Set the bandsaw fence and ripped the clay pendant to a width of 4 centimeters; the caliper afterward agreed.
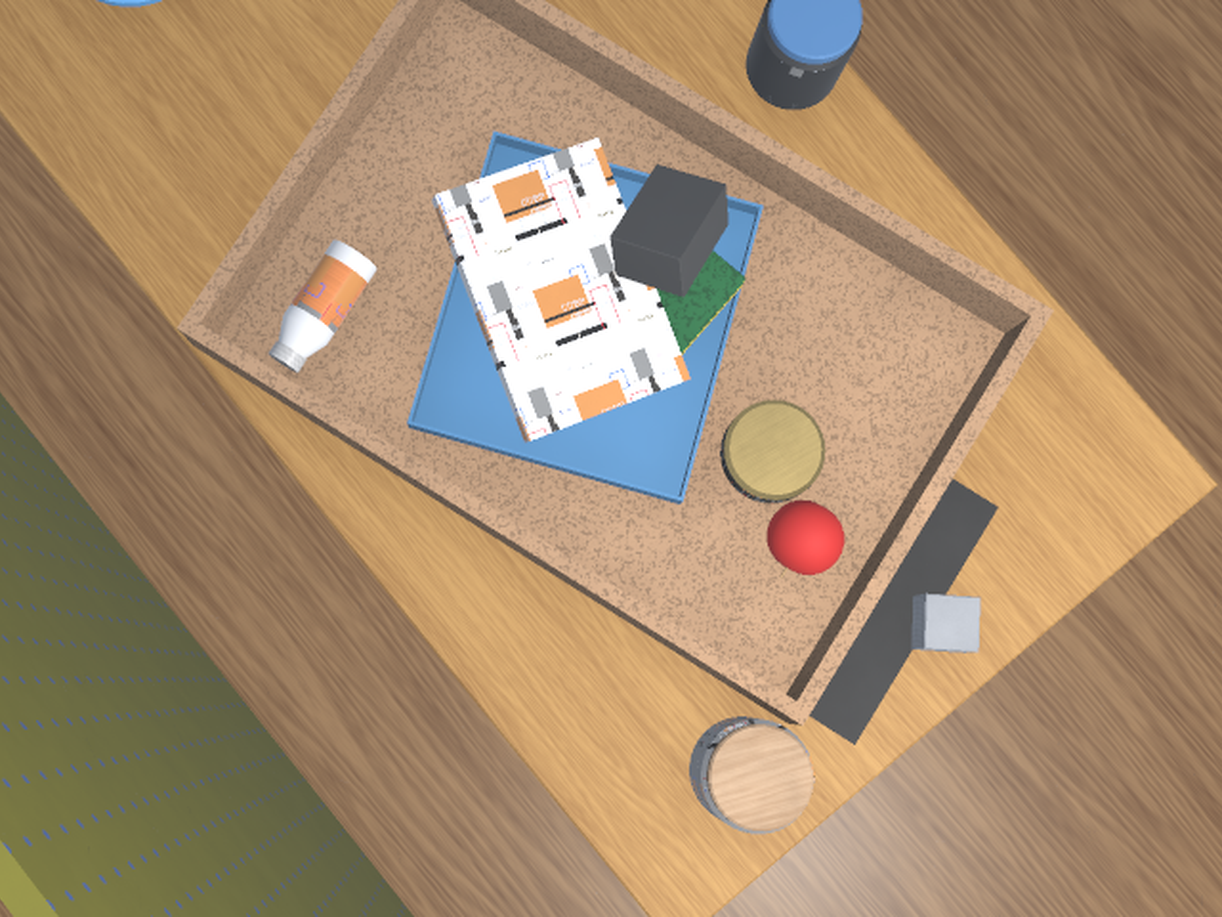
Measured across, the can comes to 9 centimeters.
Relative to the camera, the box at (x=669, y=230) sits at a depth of 132 centimeters.
